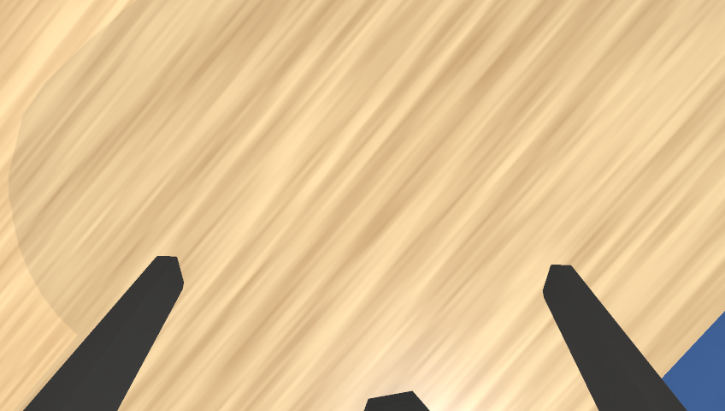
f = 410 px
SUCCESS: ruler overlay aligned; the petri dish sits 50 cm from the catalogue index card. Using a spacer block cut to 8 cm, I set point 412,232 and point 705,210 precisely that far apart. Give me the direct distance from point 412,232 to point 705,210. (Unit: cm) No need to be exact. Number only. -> 8
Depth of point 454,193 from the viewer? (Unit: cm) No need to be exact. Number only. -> 11
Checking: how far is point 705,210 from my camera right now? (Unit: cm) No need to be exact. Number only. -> 11
